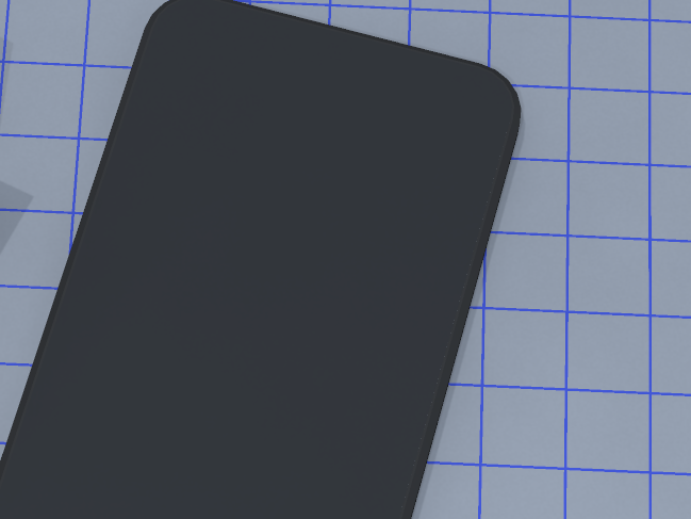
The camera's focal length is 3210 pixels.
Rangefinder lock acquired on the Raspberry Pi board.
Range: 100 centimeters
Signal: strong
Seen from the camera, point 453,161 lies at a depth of 63.2 centimeters.
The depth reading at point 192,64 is 63.9 centimeters.
